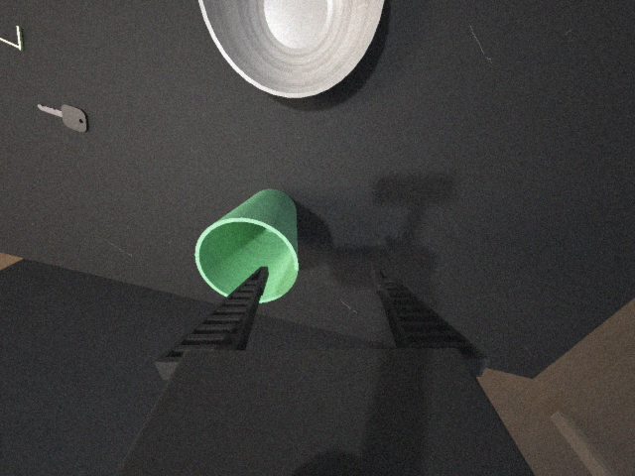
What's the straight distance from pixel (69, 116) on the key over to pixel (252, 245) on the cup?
9 inches
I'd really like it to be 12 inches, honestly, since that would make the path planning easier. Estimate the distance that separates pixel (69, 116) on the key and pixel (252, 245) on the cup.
9 inches
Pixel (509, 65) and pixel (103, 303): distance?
26.7 inches
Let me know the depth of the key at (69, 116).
9.8 inches
